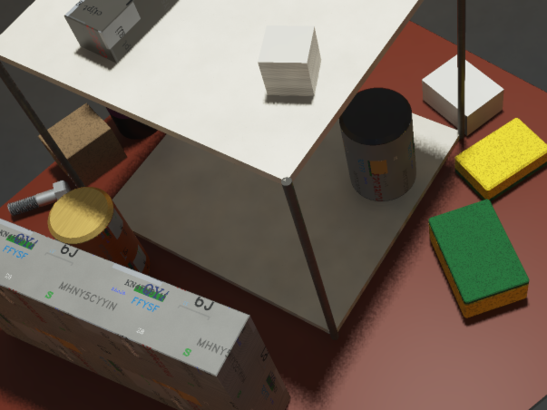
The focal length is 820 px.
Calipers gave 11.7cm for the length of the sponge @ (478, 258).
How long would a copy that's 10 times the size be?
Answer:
117cm
